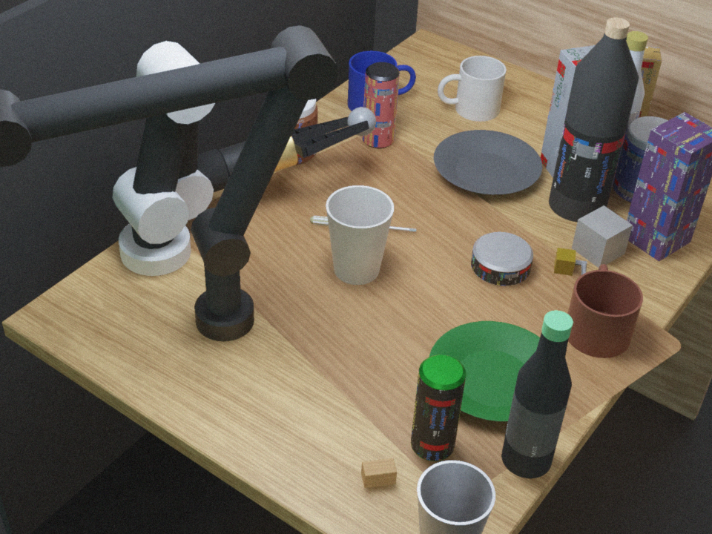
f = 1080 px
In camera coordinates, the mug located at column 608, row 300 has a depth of 146 centimetres.
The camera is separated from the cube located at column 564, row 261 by 152 centimetres.
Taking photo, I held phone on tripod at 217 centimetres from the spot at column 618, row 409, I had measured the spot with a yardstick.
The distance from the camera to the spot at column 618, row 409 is 217 centimetres.
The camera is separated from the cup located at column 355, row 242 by 144 centimetres.
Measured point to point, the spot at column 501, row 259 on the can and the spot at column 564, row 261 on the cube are 9 centimetres apart.
